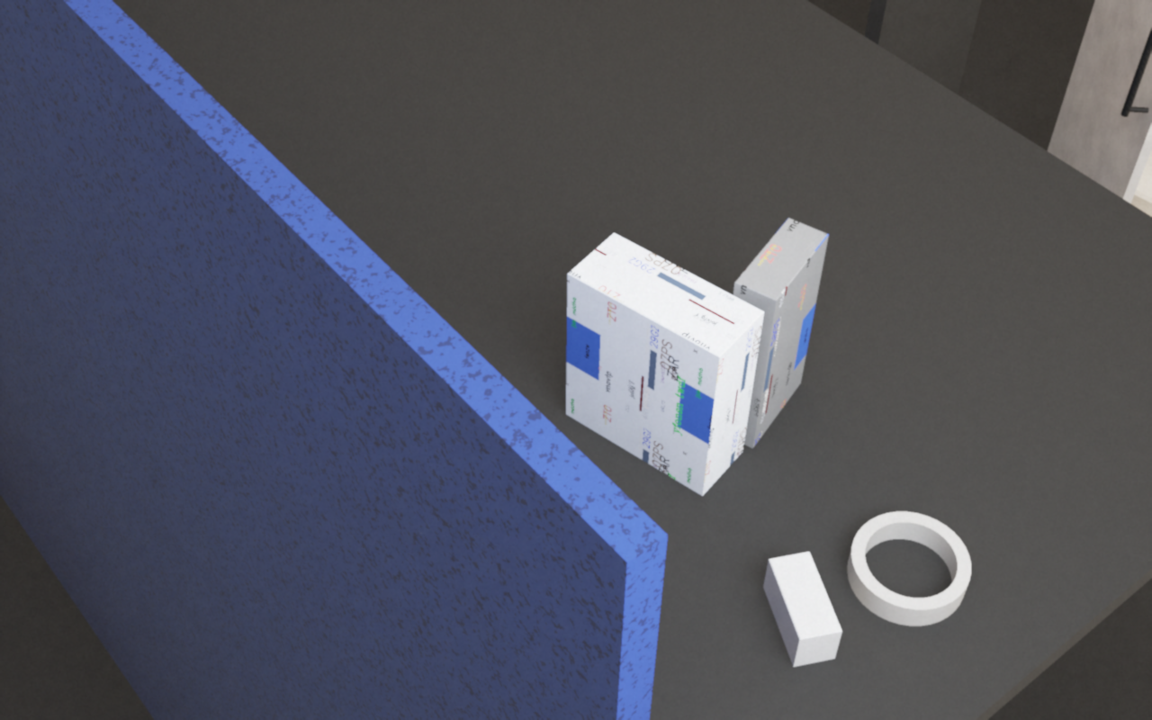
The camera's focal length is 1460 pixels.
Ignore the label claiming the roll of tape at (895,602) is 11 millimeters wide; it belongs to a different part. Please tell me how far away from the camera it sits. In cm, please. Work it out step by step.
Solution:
Physical size ≈ 9.6 cm
Opposite edges: (851, 552), (967, 585)
Size in the image = sqrt((967 - 851)^2 + (585 - 552)^2) = 121 px
Depth = focal length * physical size / size in the image = 1460 * 9.6 / 121 = 115.8 cm
